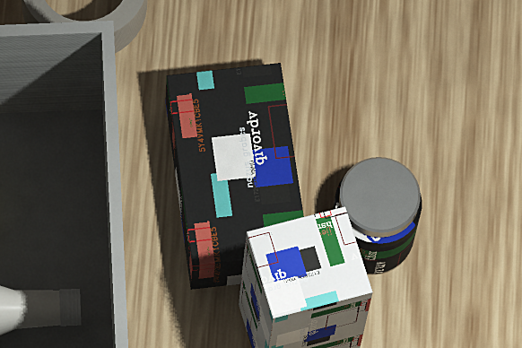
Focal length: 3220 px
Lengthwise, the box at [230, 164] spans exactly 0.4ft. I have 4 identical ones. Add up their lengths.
1.6ft.
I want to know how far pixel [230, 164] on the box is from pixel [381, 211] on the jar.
0.4ft.
